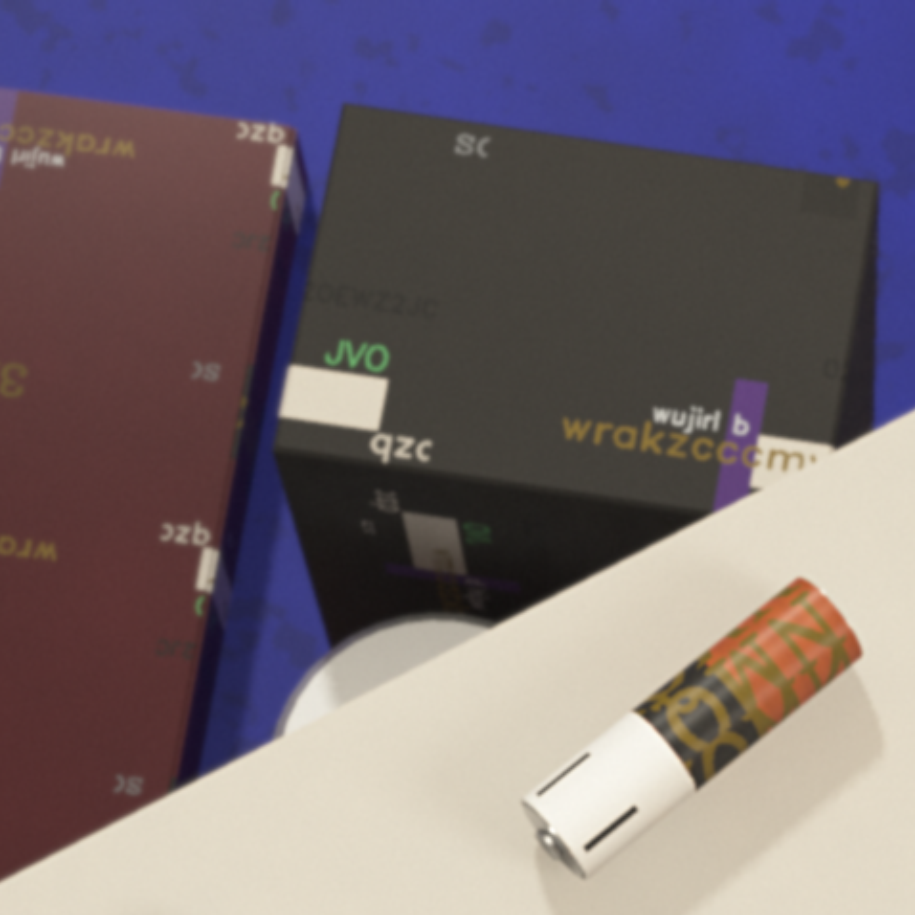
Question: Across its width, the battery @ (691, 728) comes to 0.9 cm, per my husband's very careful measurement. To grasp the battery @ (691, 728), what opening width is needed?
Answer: The battery @ (691, 728) measures 0.9 cm across.

